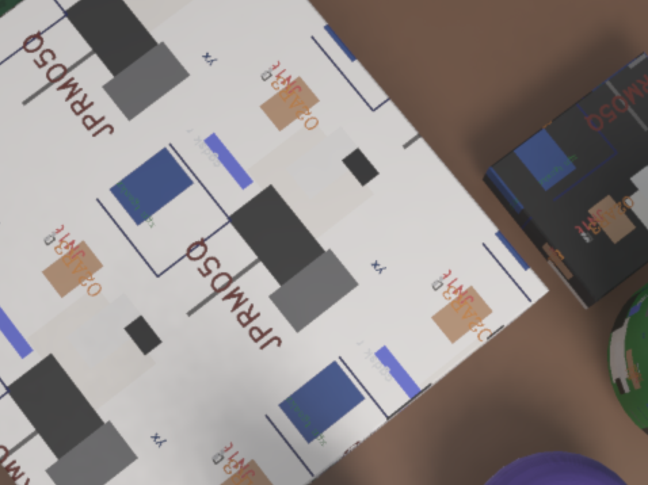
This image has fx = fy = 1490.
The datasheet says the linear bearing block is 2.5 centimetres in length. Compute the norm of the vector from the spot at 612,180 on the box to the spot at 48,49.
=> 24.6 centimetres
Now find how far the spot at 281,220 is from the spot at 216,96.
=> 5.7 centimetres
